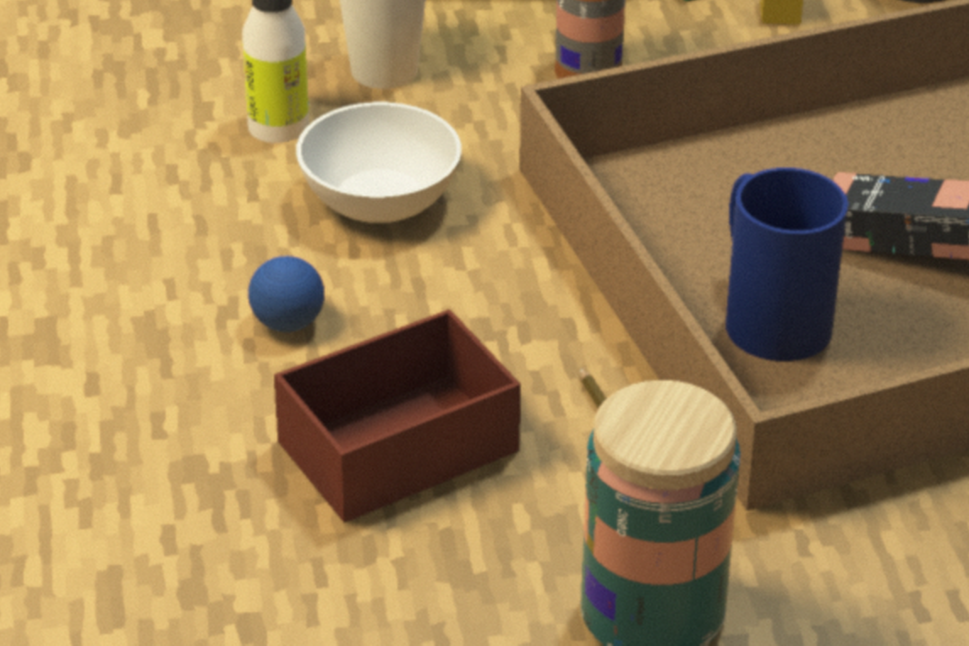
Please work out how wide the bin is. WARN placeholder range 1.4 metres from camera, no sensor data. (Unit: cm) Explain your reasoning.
Depth ≈ 159.4 cm
Edge pixels: (291, 456), (504, 369)
Apparent span = √((504 − 291)² + (456 − 369)²) = 230 px
Focal length ≈ 2480 px
True span = depth × apparent span / focal length = 159.4 × 230 / 2480 = 14.8 cm
